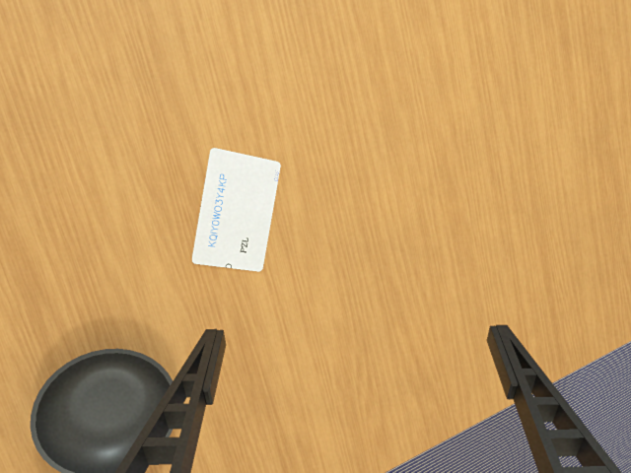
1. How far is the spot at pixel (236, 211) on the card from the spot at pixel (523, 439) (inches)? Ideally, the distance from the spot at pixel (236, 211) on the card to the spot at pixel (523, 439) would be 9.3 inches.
49.6 inches.
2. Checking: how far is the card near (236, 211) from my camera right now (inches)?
15.5 inches.
